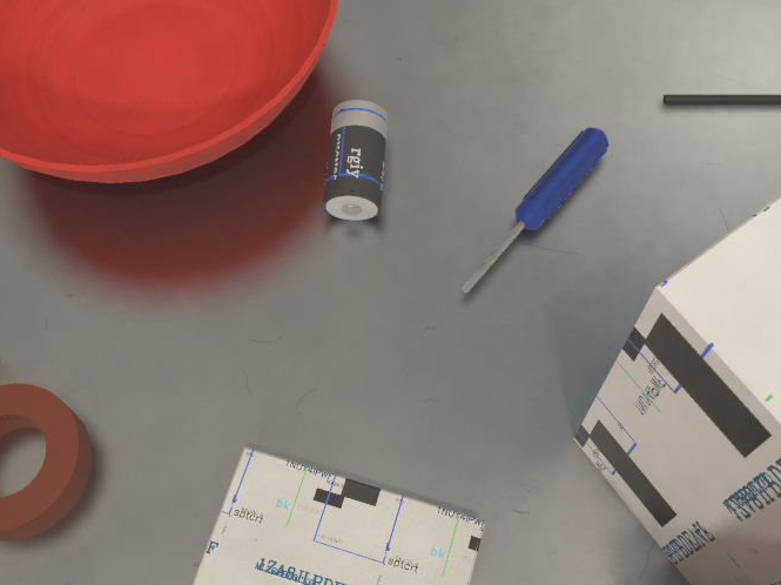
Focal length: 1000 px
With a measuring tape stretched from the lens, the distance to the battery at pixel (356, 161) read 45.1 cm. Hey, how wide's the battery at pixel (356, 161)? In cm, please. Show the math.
Depth = 45.1 cm (as stated)
Endpoints: (327, 158), (383, 162)
Size in the image = √((383 − 327)² + (162 − 158)²) = 56 px
Real size = depth × size in the image / focal length = 45.1 × 56 / 1000 = 2.5 cm
